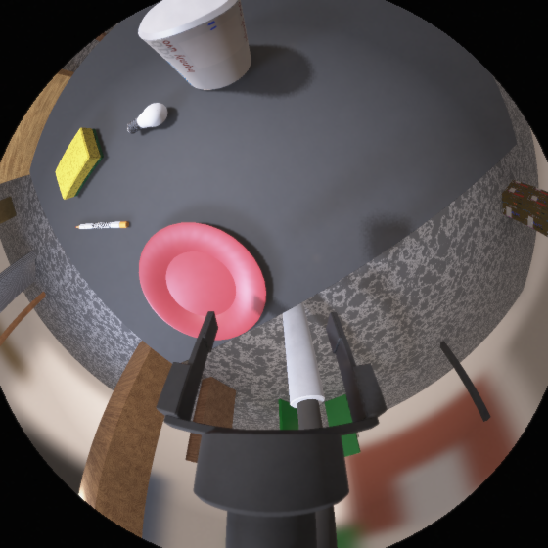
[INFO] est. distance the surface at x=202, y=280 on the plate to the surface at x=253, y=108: 212 millimetres.
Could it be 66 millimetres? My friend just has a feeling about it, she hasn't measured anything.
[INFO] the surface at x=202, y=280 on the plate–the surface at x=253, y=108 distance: 212 millimetres.
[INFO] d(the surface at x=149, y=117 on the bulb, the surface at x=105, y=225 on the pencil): 158 millimetres.
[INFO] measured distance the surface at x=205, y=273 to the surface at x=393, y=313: 1390 millimetres.
